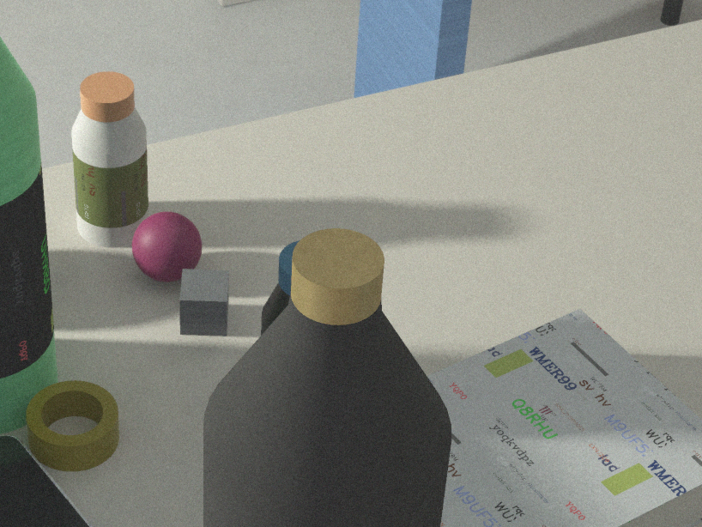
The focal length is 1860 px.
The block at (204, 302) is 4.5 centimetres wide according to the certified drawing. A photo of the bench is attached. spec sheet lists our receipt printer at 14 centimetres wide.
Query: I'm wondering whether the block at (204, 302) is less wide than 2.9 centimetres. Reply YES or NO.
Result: NO
